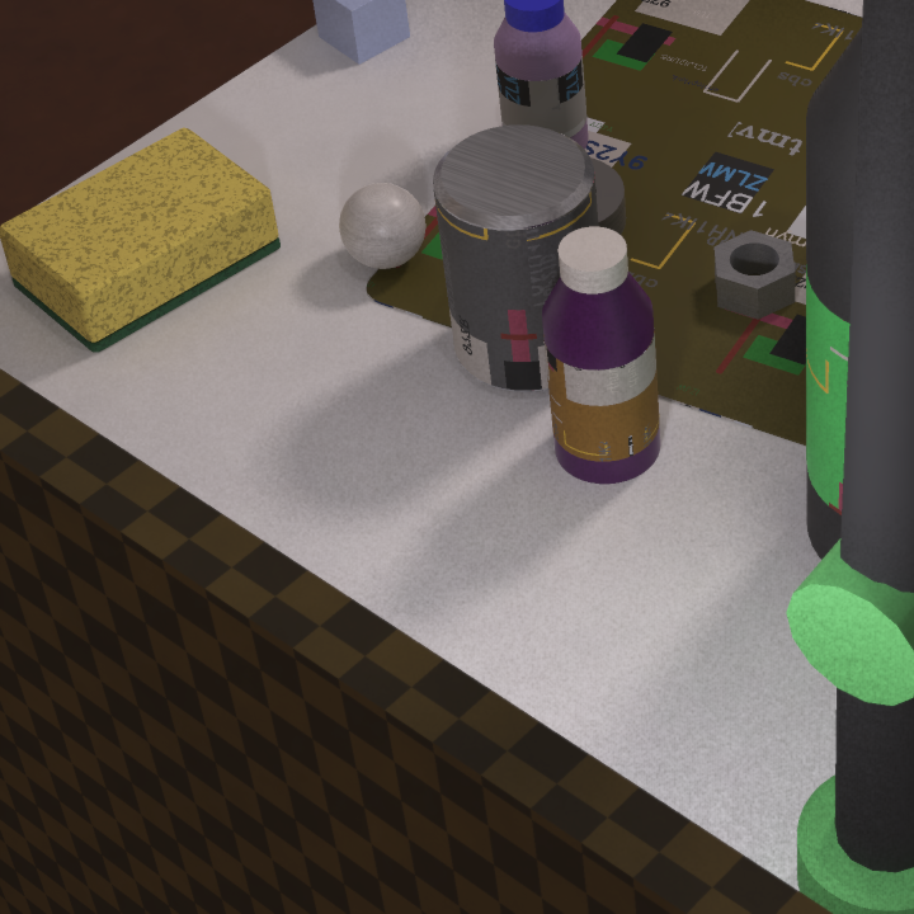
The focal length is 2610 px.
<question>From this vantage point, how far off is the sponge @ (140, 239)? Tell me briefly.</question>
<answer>50in, roughly.</answer>
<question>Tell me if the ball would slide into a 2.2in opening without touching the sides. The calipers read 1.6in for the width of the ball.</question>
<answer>Yes</answer>
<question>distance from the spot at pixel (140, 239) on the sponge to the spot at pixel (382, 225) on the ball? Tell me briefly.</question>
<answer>4.5in</answer>
